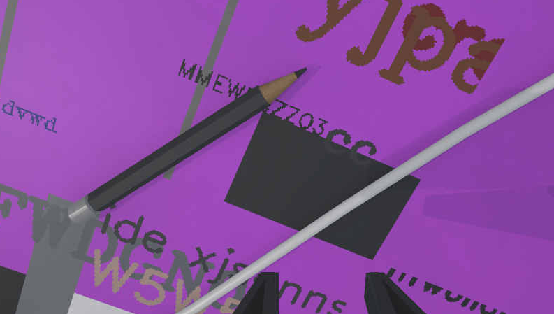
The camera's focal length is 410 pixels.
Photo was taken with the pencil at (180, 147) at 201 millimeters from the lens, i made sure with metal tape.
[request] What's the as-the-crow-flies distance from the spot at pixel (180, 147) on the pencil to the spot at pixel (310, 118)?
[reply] About 66 millimeters.
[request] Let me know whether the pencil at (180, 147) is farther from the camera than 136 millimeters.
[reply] Yes.
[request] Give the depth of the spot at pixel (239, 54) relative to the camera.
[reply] About 196 millimeters.
